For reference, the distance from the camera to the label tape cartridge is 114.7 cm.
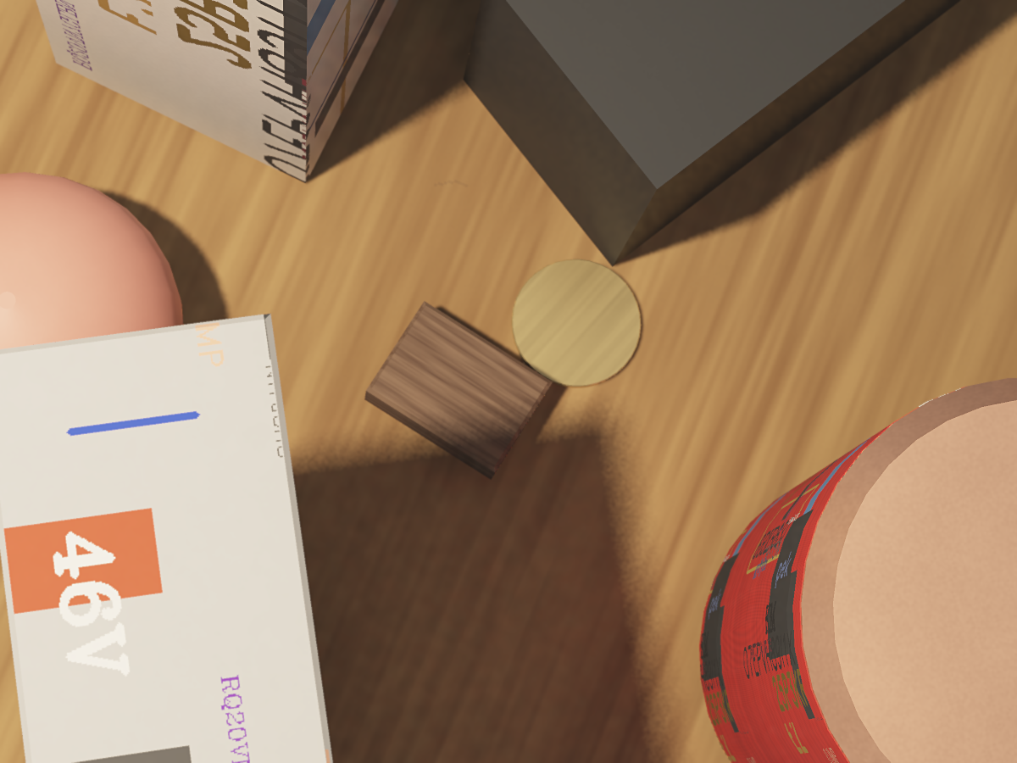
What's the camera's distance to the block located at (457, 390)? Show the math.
Physical size ≈ 2.9 cm
Edges: (393, 349), (521, 431)
Size in the image = √((521 - 393)² + (431 - 349)²) = 152 px
Focal length ≈ 2610 px
Distance = focal length · physical size / size in the image = 2610 · 2.9 / 152 = 49.8 cm
